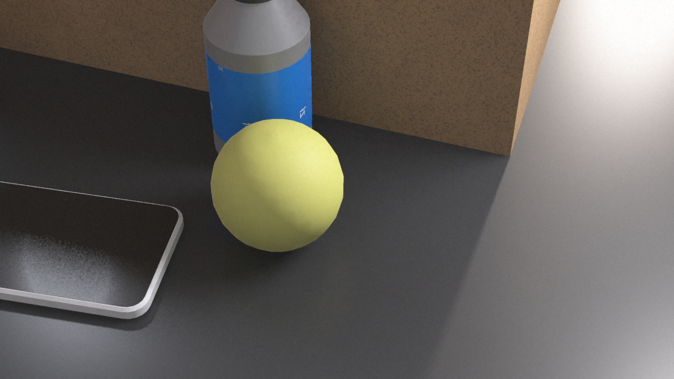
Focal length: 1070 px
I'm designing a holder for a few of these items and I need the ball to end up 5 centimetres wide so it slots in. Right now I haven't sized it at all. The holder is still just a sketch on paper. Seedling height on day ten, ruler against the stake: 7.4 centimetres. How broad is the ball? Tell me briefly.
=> Around 6.5 centimetres across.
